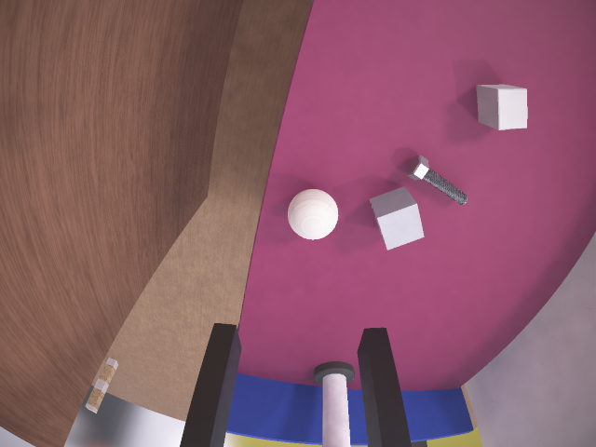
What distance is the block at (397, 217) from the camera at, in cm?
28.4
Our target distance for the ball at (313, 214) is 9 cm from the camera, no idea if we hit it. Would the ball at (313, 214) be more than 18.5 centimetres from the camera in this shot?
yes
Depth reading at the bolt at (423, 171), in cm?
27.8
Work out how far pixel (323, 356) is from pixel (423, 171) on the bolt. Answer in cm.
40.3
